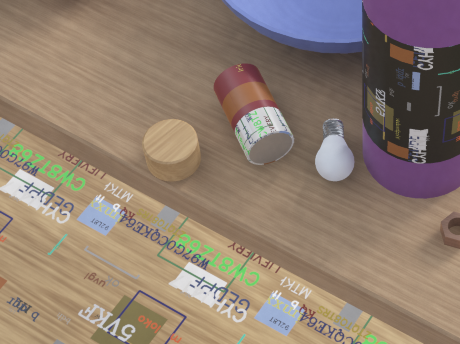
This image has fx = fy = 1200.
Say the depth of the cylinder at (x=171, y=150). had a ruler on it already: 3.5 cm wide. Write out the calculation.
True size = 3.5 cm, as given
Edge pixels: (145, 155), (198, 144)
Size in pixels = √((198 − 145)² + (155 − 144)²) = 54 px
Depth = focal length × true size / size in pixels = 1200 × 3.5 / 54 = 77.8 cm
